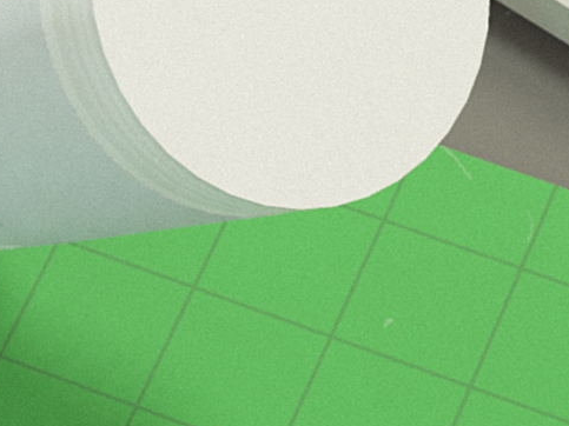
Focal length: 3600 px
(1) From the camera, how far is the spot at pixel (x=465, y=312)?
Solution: roughly 23 in
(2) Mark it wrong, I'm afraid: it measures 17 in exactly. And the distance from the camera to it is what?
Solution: 17 in
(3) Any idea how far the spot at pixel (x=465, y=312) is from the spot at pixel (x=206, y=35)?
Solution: roughly 4 in
